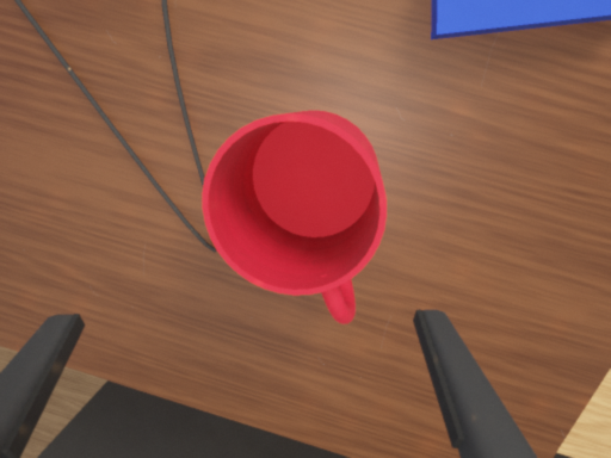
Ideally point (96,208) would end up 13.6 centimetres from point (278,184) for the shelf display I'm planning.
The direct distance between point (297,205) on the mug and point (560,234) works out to 17 centimetres.
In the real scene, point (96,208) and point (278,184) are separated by 14.2 centimetres, point to point.
